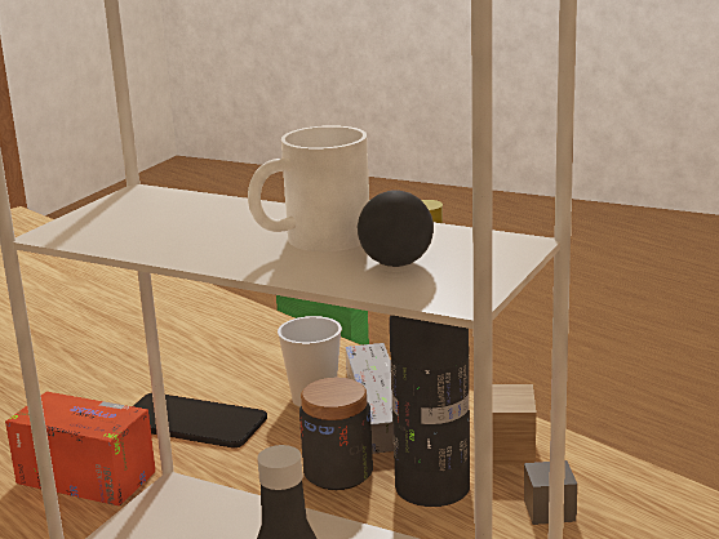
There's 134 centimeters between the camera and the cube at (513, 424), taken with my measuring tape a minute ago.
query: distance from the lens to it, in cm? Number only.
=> 134
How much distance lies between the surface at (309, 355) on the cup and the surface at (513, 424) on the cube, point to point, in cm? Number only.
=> 29
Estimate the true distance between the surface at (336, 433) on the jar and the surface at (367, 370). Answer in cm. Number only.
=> 23
